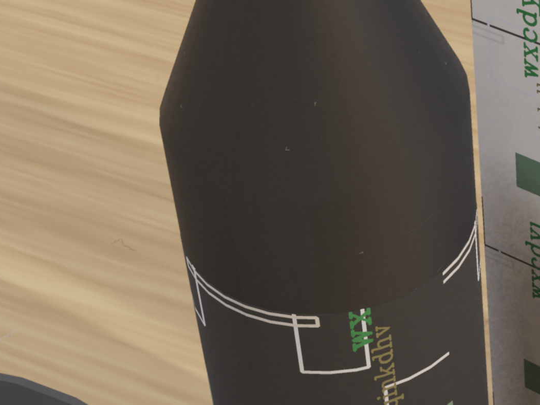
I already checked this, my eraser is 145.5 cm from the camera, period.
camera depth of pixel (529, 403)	57.8 cm
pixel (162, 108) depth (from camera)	46.7 cm
